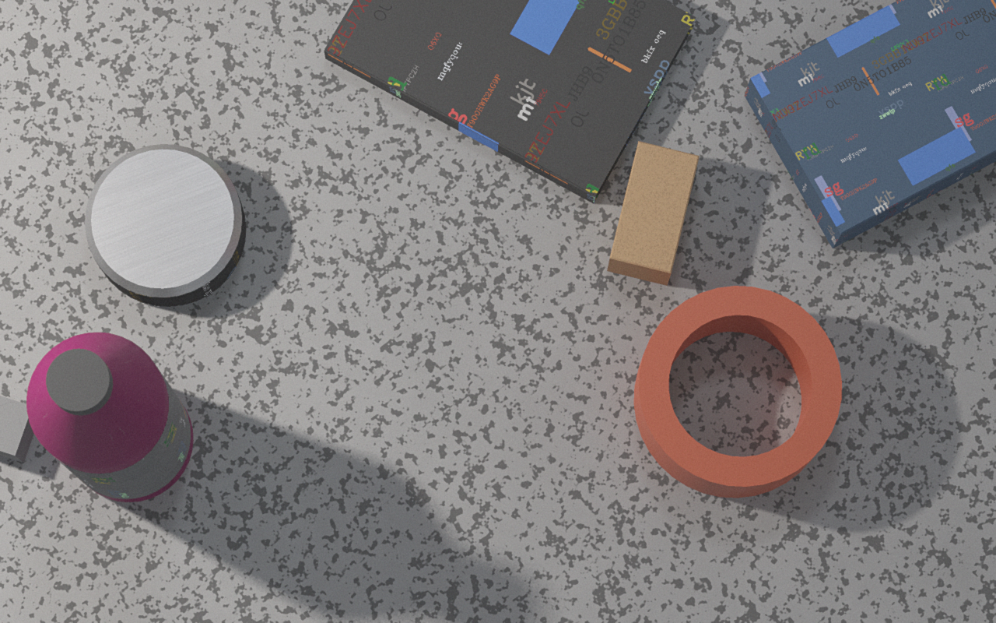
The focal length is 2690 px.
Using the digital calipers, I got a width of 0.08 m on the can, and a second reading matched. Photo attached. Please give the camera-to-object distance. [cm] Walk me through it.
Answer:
Physical span = 8.0 cm (from the question)
Opposite edges: (95, 260), (236, 190)
Span in the image = √((236 − 95)² + (260 − 190)²) = 157 px
Distance = focal length × physical span ÷ span in the image = 2690 × 8.0 ÷ 157 = 137.1 cm
